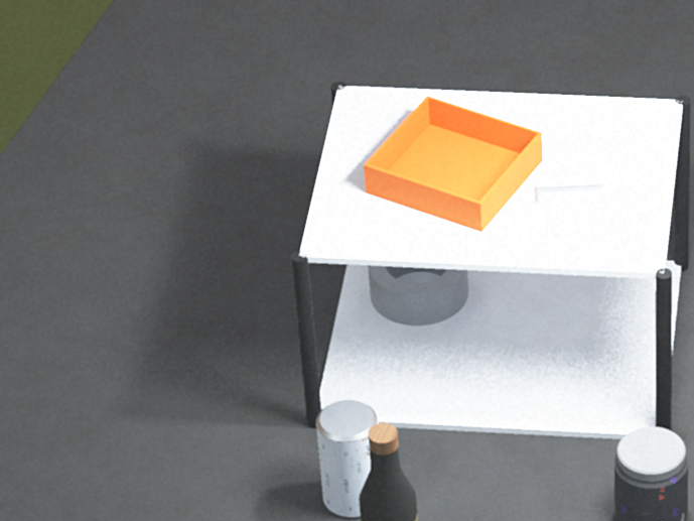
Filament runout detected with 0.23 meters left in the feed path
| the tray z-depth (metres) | 3.73 |
